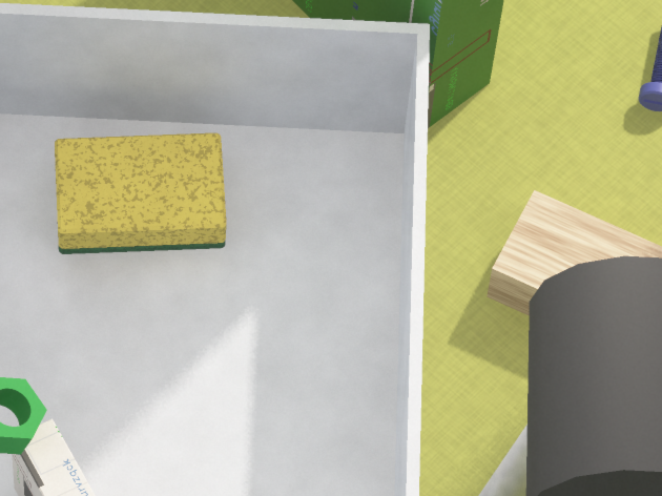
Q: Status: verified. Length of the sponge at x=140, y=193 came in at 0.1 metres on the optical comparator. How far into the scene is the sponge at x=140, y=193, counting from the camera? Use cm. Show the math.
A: Real span ≈ 10.0 cm (your figure)
Endpoints: (57, 196), (224, 190)
Span in pixels = √((224 - 57)² + (196 - 190)²) = 167 px
Focal length ≈ 3610 px
Distance from the camera = focal length × real span / span in pixels = 3610 × 10.0 / 167 = 216.2 cm
